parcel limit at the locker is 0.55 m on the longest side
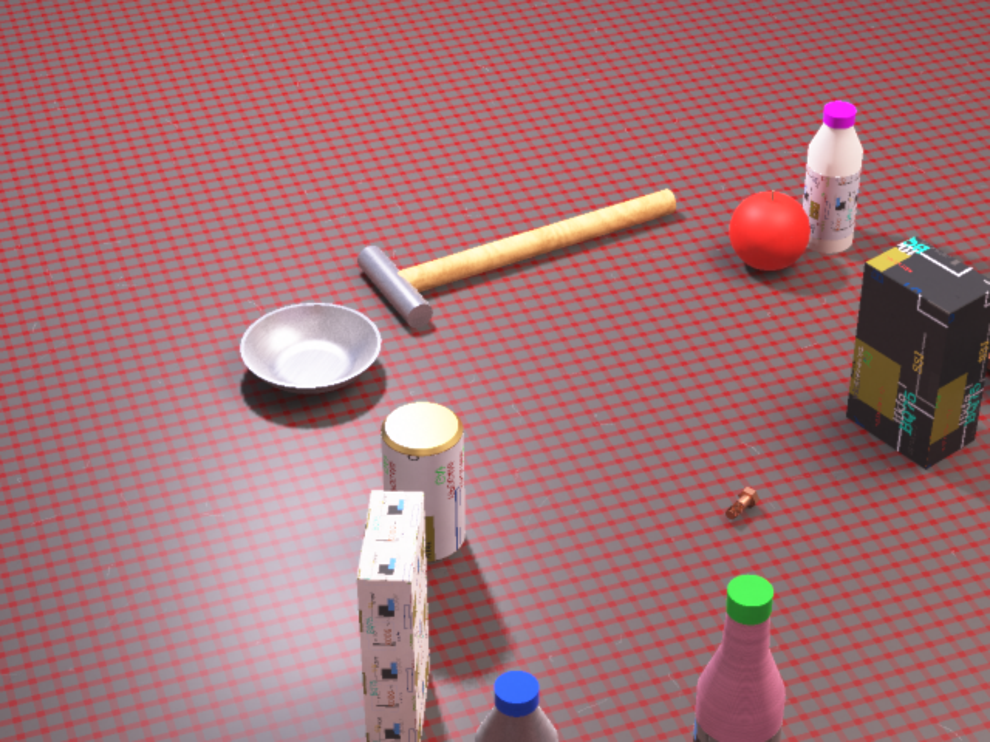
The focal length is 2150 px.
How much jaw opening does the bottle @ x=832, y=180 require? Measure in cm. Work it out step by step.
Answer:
Depth ≈ 207.6 cm
Endpoints: (805, 174), (859, 180)
Size in the image = √((859 − 805)² + (180 − 174)²) = 54 px
Physical size = depth × size in the image / focal length = 207.6 × 54 / 2150 = 5.2 cm
